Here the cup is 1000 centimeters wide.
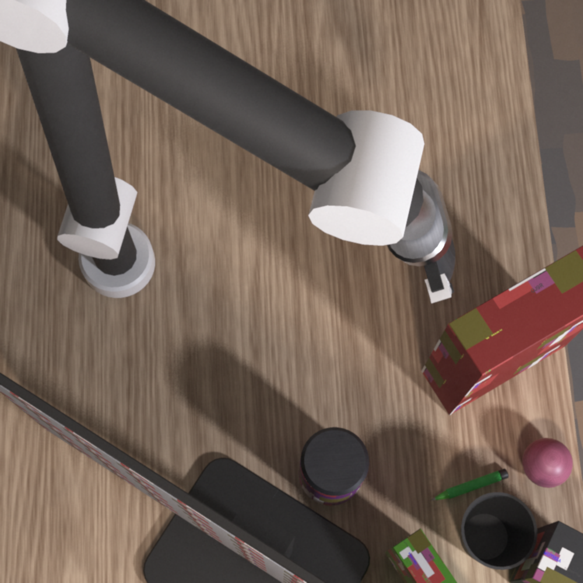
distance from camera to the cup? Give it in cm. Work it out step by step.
1000 centimeters can't be right, so I'll go by the picture.
True size ≈ 8.4 cm
Opposite edges: (465, 513), (533, 548)
Size in the image = √((533 − 465)² + (548 − 513)²) = 76 px
Focal length ≈ 1090 px
Depth = focal length × true size / size in the image = 1090 × 8.4 / 76 = 120.5 cm
